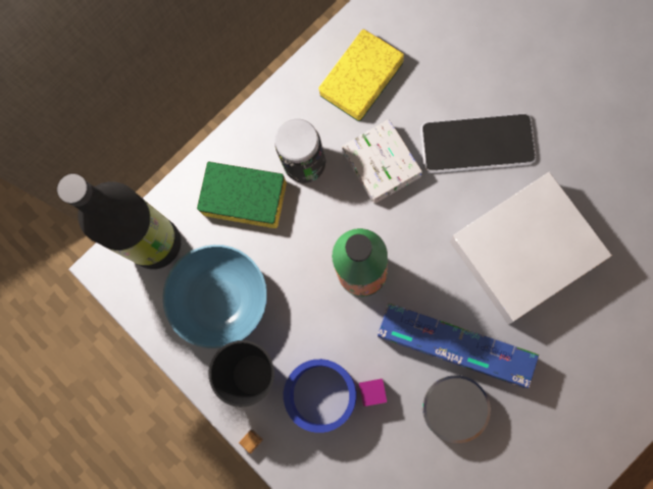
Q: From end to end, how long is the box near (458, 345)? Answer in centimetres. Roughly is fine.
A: 20 cm
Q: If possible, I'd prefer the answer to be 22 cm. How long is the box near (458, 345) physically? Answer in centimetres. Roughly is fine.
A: 20 cm
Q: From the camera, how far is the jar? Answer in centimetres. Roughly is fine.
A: 100 cm
